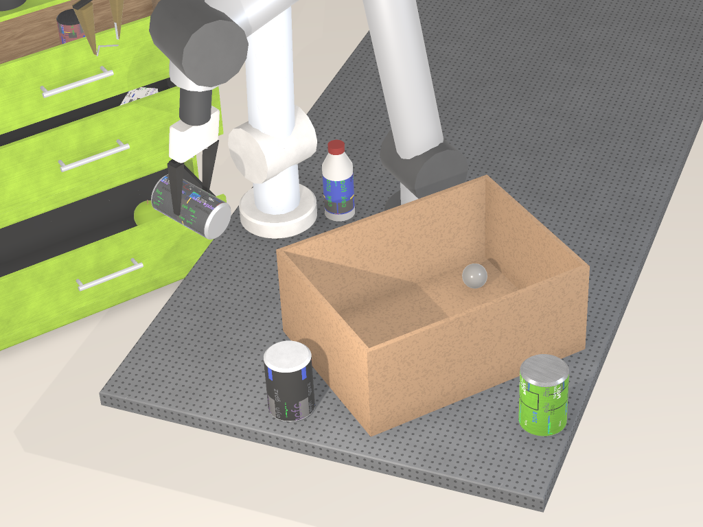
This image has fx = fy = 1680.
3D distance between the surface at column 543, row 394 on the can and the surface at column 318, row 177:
0.81 meters
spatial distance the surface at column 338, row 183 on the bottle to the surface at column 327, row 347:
0.45 meters
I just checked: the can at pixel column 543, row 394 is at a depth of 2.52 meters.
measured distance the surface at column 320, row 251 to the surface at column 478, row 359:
0.32 meters
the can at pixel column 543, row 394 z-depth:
2.52 meters
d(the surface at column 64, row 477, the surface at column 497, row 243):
1.19 meters
